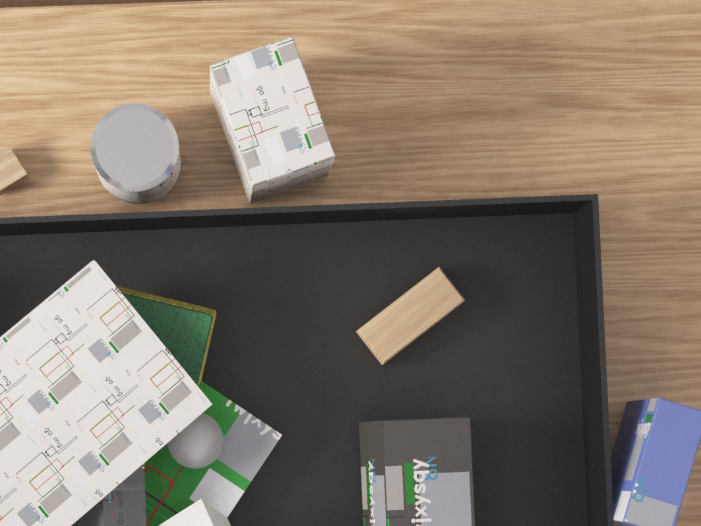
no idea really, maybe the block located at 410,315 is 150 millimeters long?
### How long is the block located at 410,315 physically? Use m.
0.08

